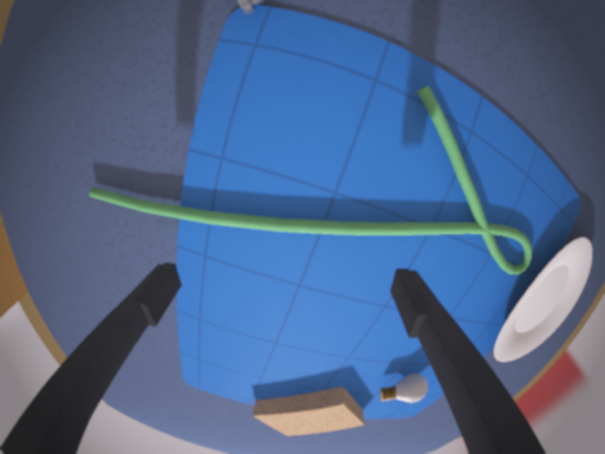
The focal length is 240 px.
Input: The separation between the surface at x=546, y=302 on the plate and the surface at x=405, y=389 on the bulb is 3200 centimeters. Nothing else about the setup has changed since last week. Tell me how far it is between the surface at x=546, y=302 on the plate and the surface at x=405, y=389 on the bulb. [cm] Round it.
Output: About 17 centimeters, going by the photo. Is 3200 centimeters a typo?
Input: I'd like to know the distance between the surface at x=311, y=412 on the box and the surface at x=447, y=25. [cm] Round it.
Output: 30 centimeters
